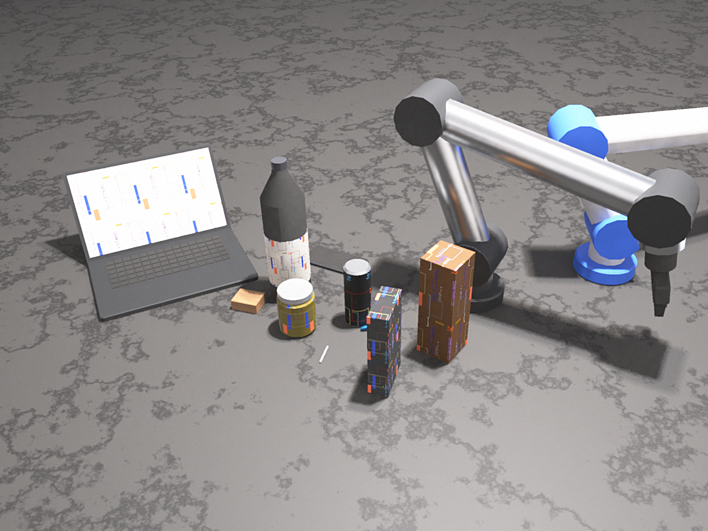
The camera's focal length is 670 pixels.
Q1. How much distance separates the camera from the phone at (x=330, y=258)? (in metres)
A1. ~1.537 m

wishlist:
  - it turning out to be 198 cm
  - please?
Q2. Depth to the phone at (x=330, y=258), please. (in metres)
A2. ~1.537 m

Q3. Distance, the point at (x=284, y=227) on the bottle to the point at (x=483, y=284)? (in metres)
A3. ~0.406 m

